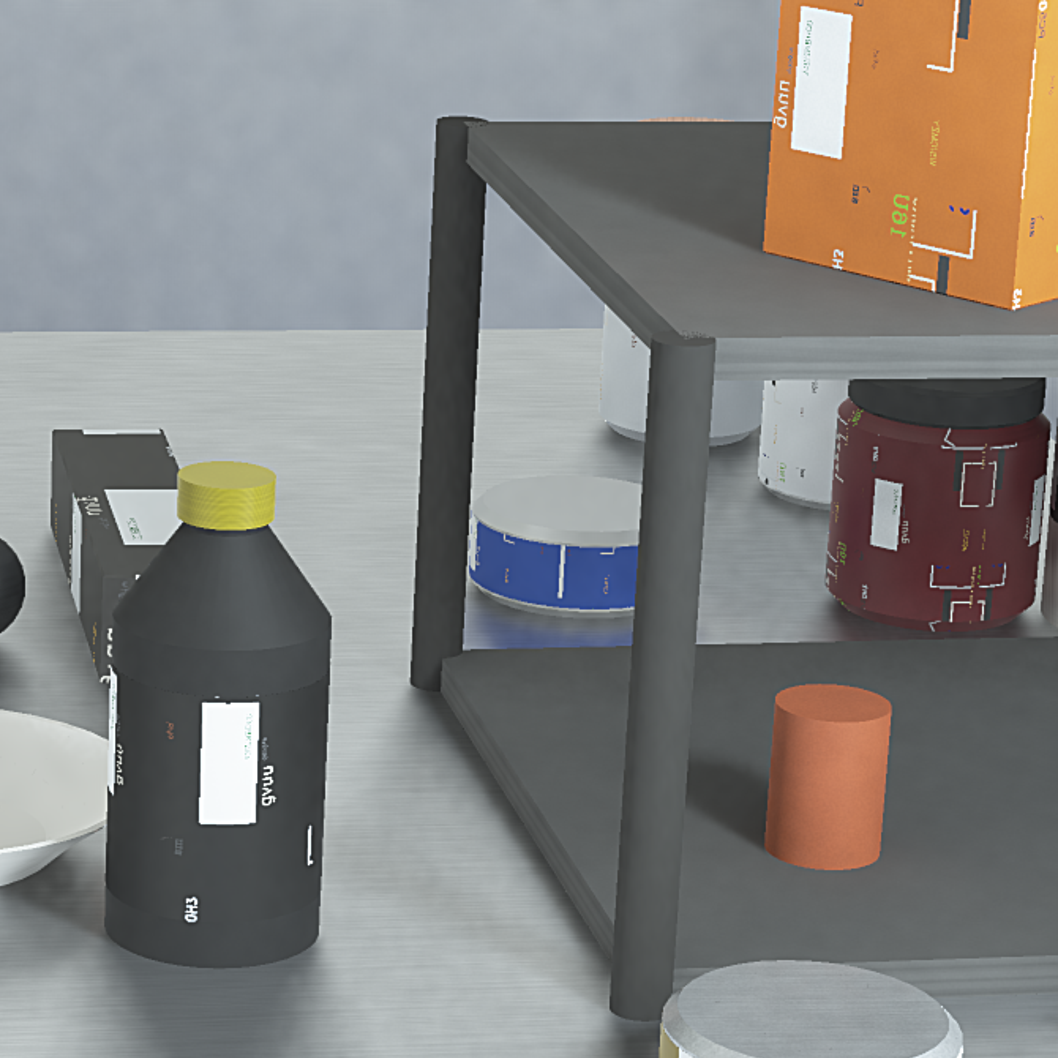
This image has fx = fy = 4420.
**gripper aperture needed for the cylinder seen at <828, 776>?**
4cm

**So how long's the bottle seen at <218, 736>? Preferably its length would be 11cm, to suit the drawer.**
16cm

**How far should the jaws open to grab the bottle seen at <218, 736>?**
7cm

